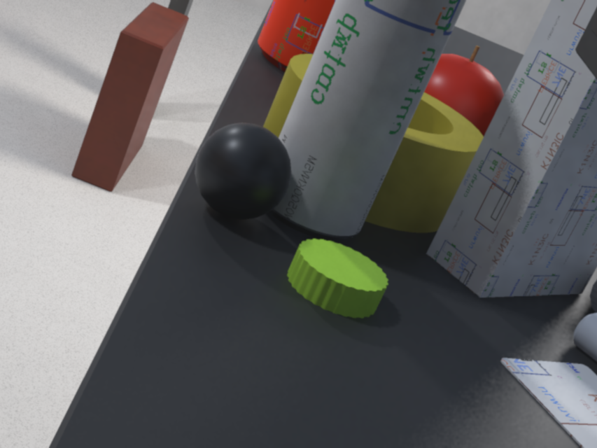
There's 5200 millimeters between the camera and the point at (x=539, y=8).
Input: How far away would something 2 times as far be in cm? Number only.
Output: 1040
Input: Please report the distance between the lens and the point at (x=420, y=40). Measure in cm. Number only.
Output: 54.4
